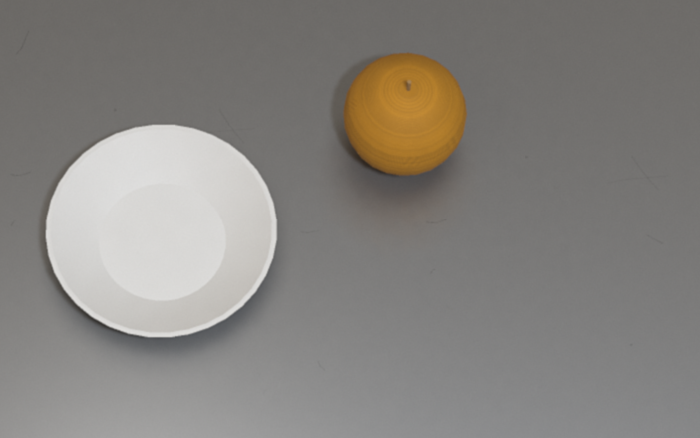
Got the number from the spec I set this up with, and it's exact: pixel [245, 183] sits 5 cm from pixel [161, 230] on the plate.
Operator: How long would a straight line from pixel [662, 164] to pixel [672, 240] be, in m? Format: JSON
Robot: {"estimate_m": 0.04}
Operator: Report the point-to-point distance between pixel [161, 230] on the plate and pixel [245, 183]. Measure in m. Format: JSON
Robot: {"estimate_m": 0.05}
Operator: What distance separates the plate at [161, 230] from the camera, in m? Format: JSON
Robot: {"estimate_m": 1.32}
